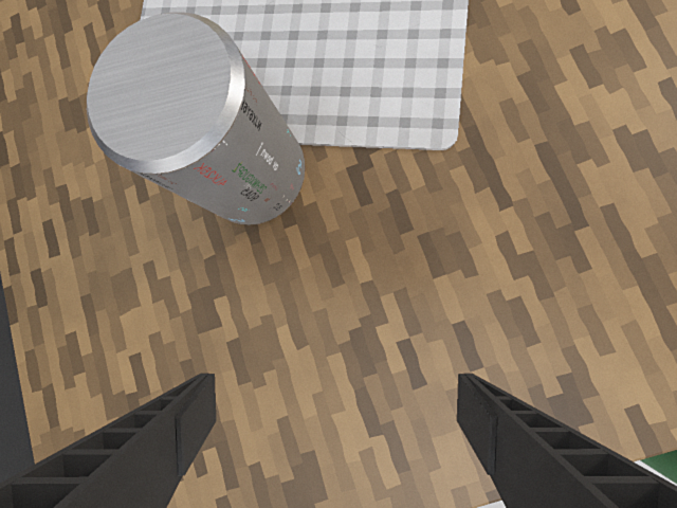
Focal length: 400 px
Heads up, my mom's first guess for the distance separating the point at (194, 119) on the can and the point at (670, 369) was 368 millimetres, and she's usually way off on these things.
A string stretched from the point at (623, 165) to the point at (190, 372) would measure 301 millimetres.
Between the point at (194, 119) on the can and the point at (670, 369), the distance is 276 millimetres.
